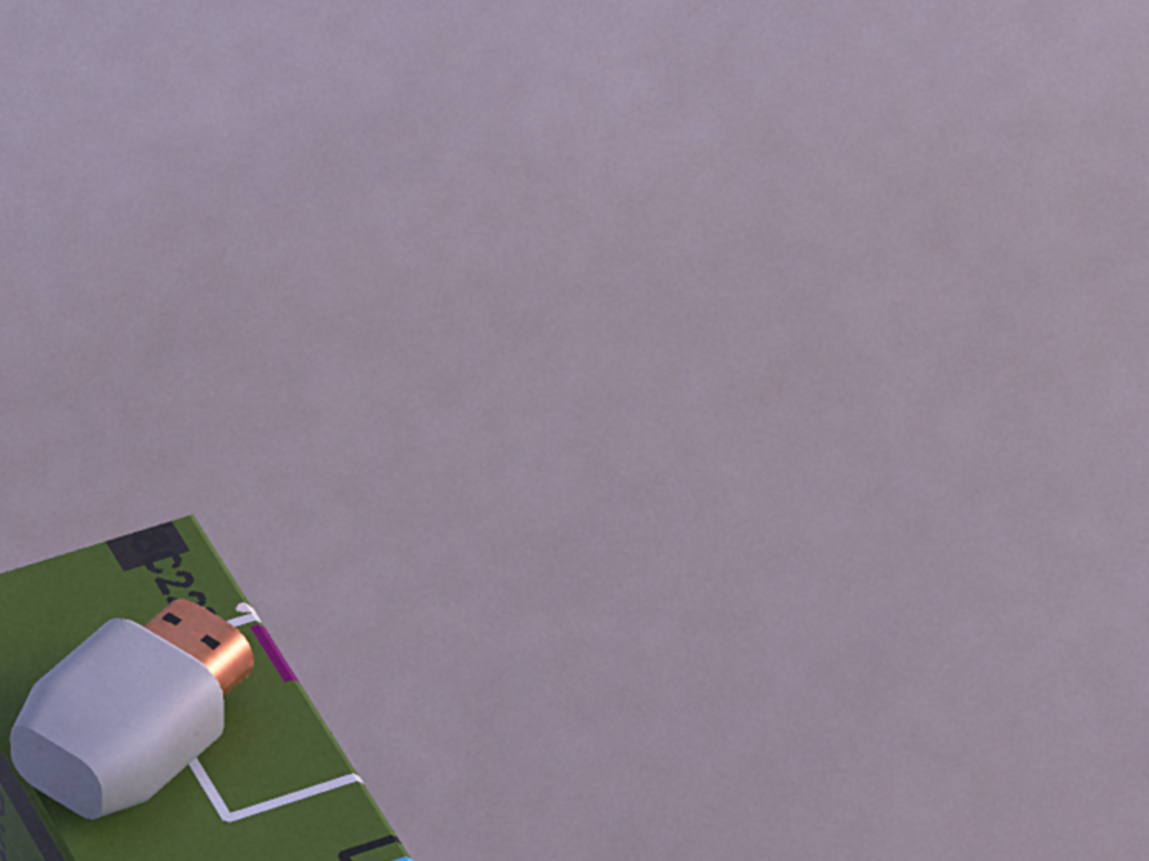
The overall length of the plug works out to 1.1 inches.
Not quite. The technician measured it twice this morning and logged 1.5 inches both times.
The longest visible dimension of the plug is 1.5 inches.
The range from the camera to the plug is 36.7 inches.
